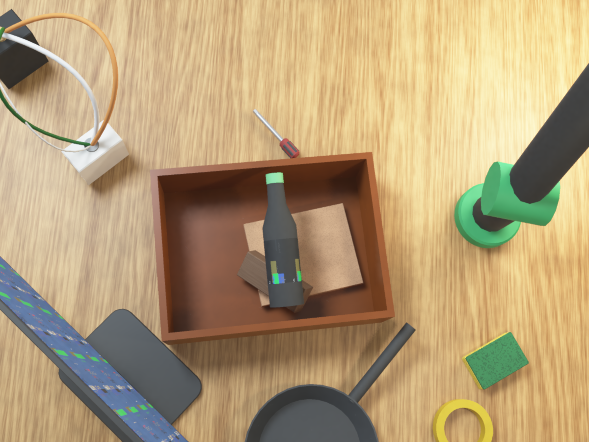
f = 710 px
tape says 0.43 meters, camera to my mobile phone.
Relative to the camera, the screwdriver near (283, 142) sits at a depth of 1.39 meters.
